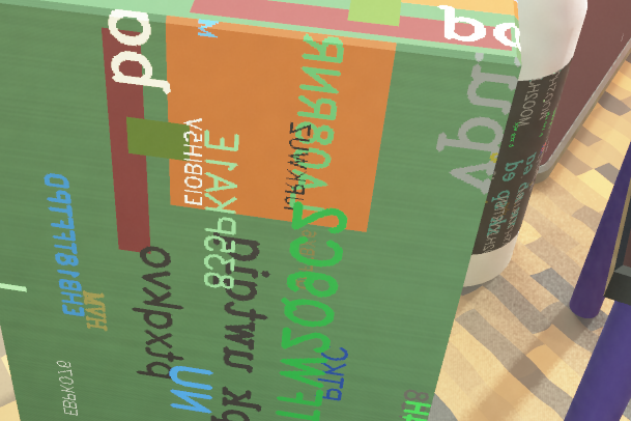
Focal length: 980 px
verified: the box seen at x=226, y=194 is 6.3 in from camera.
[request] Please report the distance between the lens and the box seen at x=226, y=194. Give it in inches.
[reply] 6.3 in
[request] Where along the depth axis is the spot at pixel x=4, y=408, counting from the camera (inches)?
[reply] 10.8 in
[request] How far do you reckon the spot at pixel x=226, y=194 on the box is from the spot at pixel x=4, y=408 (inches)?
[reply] 5.8 in
